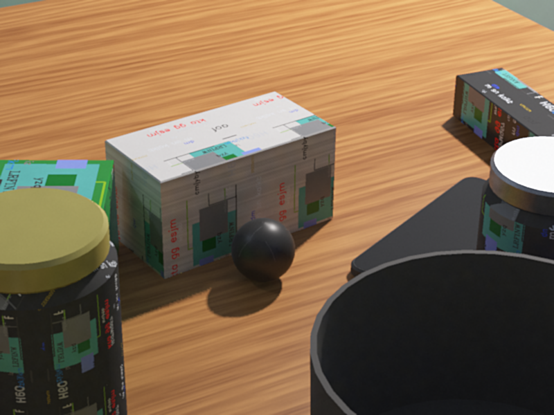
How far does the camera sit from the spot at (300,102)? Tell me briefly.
The depth is 40.1 inches.
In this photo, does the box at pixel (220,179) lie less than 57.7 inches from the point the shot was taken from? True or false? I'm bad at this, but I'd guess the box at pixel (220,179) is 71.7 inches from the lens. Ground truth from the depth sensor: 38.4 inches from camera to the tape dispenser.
True.
